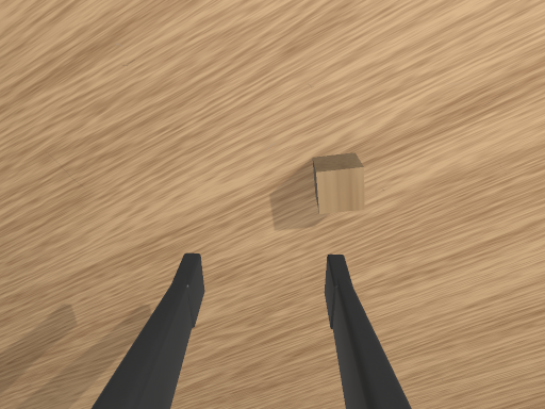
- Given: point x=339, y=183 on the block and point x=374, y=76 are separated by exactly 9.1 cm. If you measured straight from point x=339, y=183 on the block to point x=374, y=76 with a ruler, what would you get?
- 9.1 cm
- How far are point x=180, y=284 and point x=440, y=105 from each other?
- about 25.5 cm
